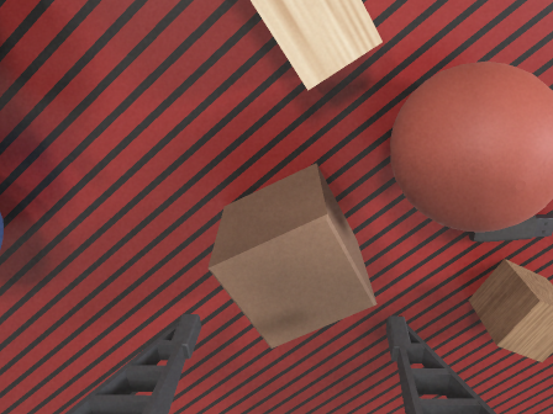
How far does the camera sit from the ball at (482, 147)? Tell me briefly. 4.5 inches from the camera.
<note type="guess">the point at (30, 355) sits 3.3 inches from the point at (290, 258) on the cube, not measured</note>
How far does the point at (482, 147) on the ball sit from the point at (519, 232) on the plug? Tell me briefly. 4.3 inches
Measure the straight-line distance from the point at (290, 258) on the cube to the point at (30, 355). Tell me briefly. 7.4 inches
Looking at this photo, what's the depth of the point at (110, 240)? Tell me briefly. Maybe 8.2 inches.
